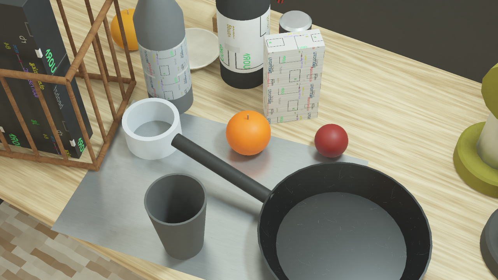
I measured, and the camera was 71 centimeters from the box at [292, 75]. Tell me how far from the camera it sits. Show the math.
Distance = 71.0 cm (as stated)
There's nothing to calculate: the depth is 71.0 cm.
